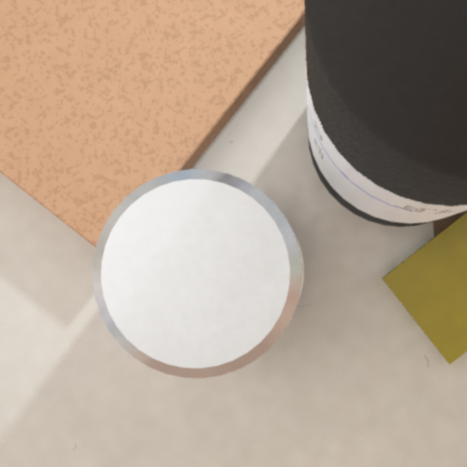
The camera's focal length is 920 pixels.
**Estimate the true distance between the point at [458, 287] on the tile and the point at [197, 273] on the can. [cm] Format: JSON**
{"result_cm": 14.9}

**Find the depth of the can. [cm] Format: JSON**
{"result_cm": 32}

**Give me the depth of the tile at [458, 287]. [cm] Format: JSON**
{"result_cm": 42.3}

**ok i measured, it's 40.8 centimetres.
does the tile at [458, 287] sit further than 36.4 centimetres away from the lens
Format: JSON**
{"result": true}

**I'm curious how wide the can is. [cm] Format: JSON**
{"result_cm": 7.1}

